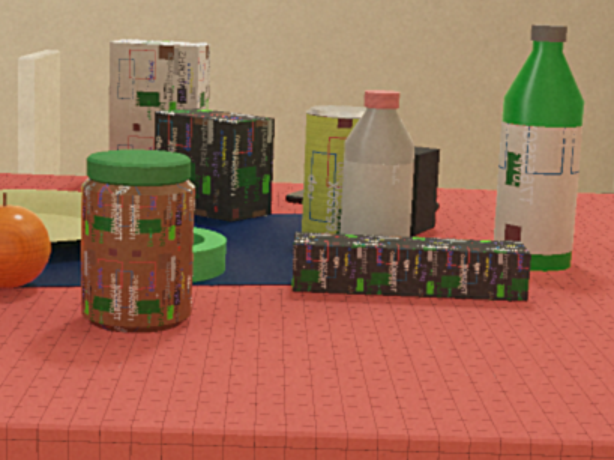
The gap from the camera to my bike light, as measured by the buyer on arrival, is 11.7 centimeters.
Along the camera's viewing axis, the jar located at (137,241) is 76.5 centimeters out.
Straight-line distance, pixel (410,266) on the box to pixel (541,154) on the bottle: 17.5 centimeters.
